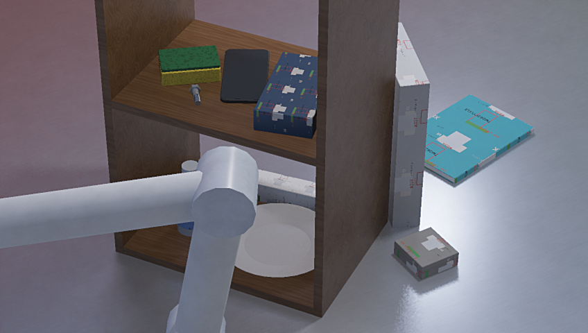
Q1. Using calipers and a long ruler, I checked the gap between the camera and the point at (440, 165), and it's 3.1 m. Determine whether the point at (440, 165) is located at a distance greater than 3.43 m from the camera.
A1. Nope.

